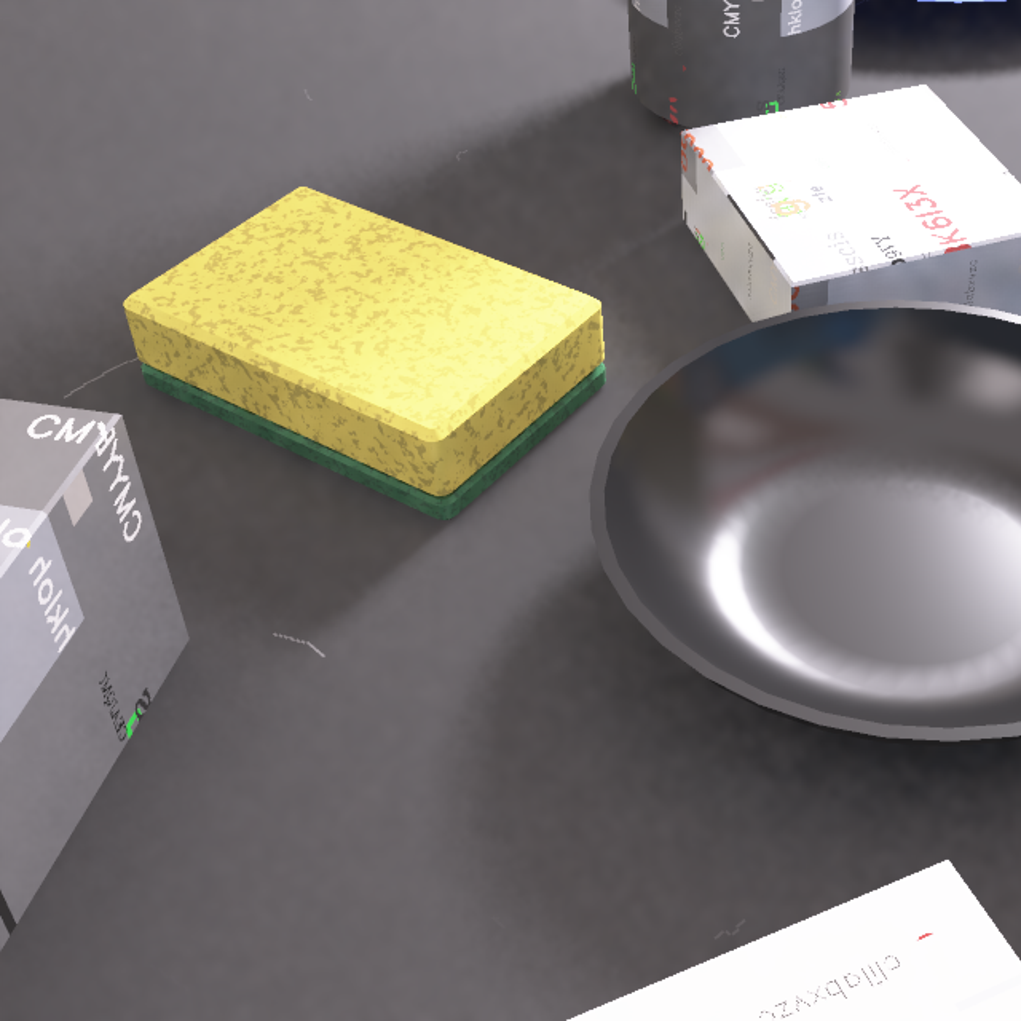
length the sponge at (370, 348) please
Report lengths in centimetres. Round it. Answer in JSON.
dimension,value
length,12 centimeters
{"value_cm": 12}
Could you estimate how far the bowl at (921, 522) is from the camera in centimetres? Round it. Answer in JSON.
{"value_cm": 47}
